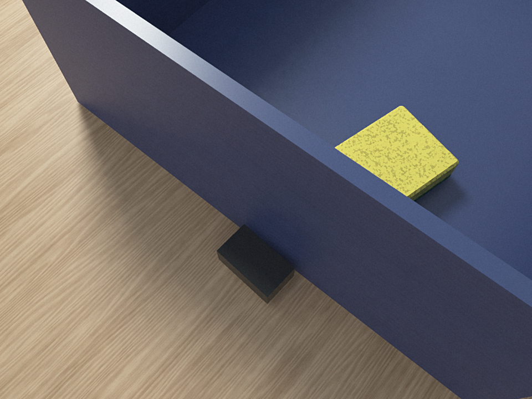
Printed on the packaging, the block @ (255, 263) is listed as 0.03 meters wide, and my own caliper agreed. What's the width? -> 0.03 meters
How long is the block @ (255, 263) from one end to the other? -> ~0.05 meters
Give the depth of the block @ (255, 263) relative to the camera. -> ~0.35 meters
